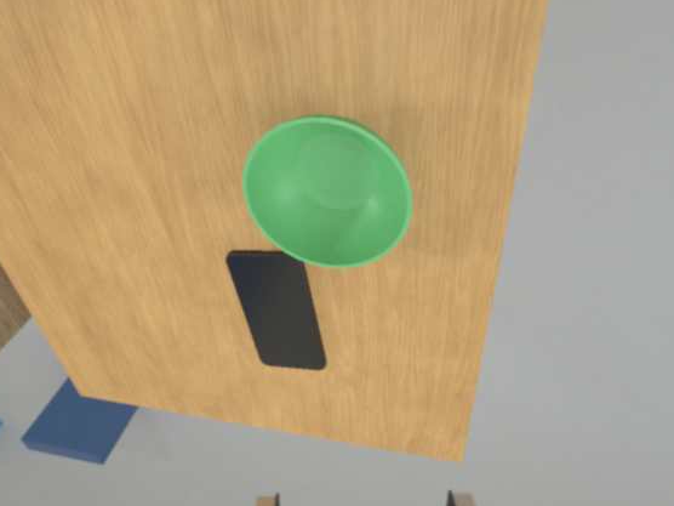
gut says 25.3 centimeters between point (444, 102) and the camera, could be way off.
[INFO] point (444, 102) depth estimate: 33.4 centimeters
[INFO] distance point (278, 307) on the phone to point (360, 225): 13.4 centimeters
